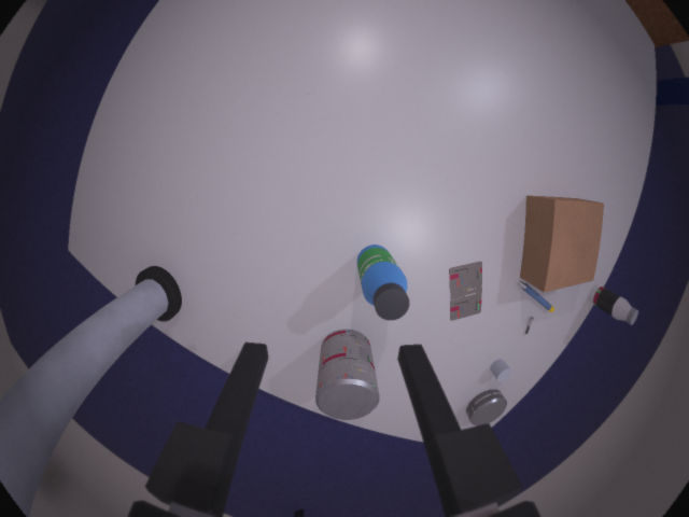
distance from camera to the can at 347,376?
25.5 centimetres
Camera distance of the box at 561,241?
25.6 centimetres
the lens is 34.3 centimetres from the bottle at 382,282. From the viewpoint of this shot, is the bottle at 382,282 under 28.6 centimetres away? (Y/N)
N
